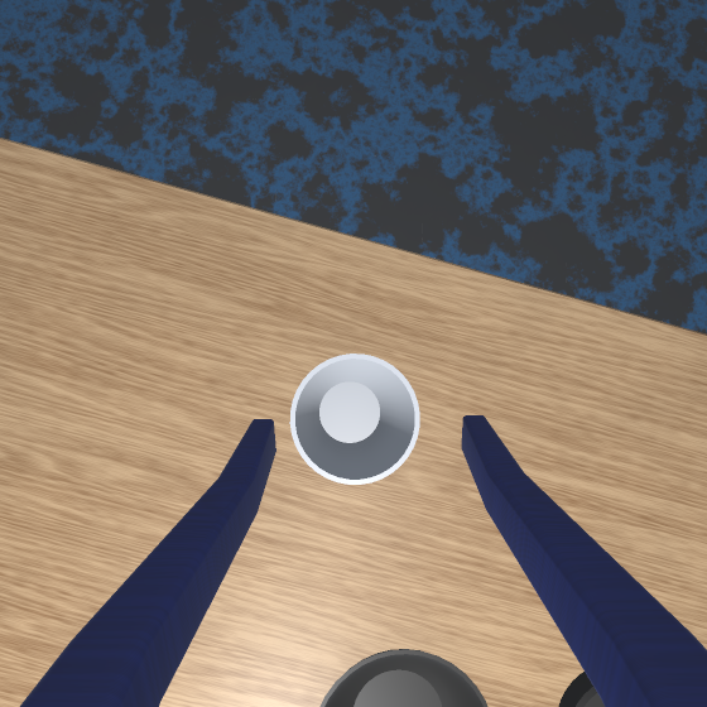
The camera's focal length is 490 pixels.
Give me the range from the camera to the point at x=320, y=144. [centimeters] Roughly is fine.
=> ~130 cm
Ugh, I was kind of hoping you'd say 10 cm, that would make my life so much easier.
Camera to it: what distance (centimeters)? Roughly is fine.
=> ~130 cm
